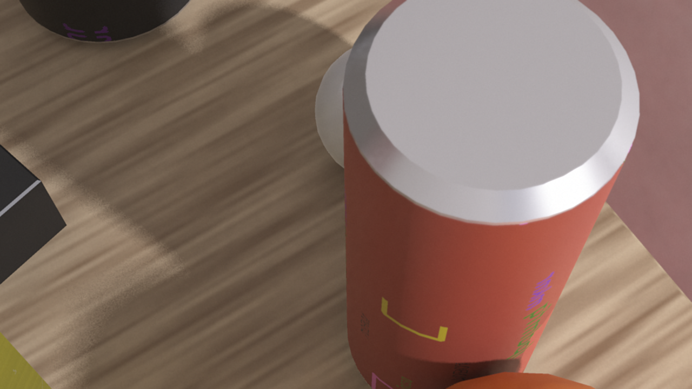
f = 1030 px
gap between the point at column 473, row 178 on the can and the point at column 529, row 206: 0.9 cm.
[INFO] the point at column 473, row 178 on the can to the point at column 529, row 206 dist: 0.9 cm
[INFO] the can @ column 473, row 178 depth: 14.9 cm
